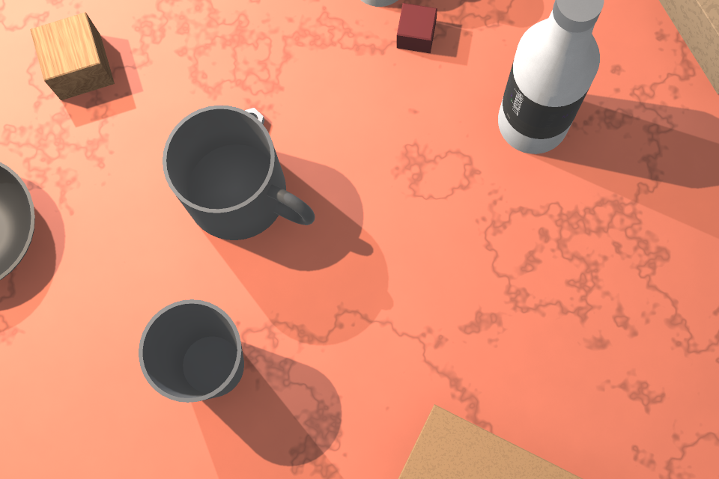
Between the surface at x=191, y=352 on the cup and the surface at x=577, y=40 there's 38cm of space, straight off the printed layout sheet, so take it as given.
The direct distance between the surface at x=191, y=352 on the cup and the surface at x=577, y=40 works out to 38cm.
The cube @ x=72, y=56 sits 86cm from the camera.
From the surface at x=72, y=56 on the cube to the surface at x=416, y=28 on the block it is 28cm.
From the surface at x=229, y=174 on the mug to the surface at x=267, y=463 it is 23cm.
